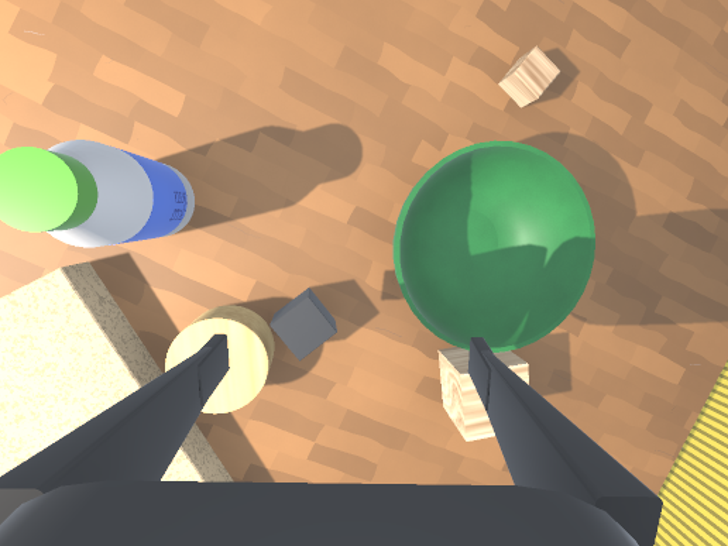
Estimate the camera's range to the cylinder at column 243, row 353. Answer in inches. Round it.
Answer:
9 in.
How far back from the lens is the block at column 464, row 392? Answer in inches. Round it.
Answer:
10 in.
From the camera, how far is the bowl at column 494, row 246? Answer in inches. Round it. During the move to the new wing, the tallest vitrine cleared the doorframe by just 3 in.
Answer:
11 in.
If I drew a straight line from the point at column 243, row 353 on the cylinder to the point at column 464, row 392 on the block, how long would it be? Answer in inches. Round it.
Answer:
5 in.
